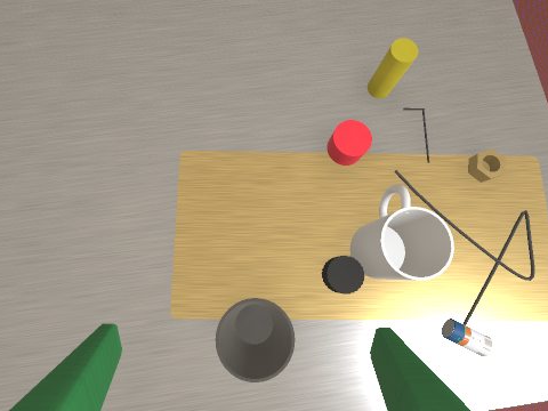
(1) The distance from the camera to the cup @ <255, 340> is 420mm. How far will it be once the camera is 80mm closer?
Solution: It works out to 340mm.
